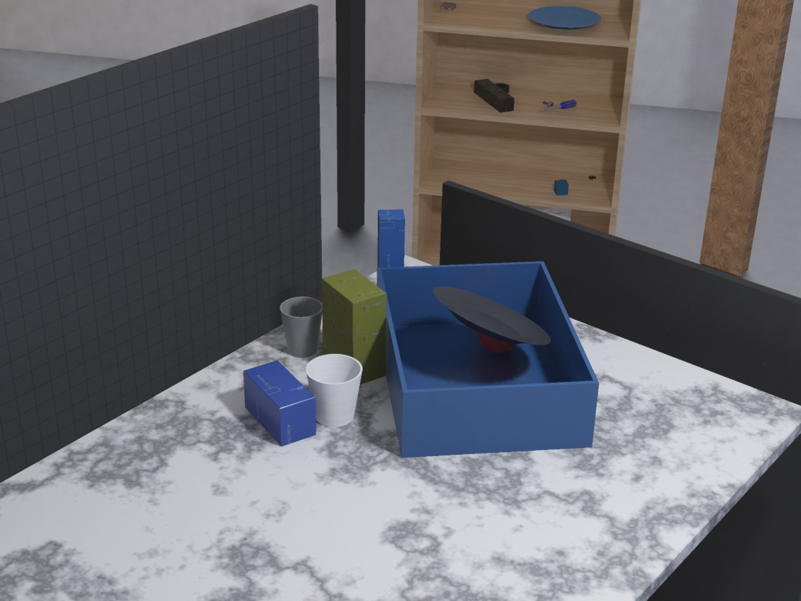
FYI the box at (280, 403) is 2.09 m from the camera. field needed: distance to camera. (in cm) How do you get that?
Distance ~ 209.0 cm (as stated)
No estimate is needed, so the answer is 209.0 cm.
